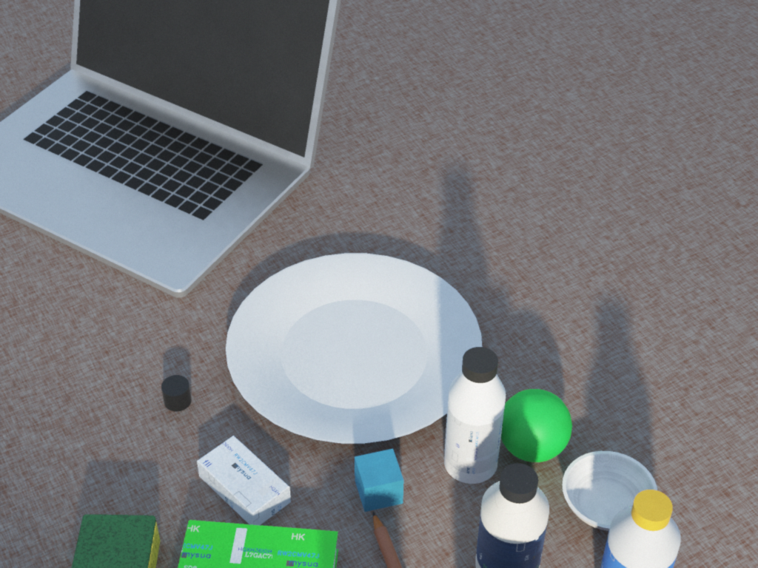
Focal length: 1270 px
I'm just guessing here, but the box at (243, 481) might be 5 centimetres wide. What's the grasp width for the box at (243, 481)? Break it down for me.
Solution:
Depth ~ 112.7 cm
Edge pixels: (225, 501), (262, 462)
Apparent span = sqrt((262 - 225)**2 + (501 - 462)**2) = 54 px
Actual span = depth * apparent span / focal length = 112.7 * 54 / 1270 = 4.8 cm
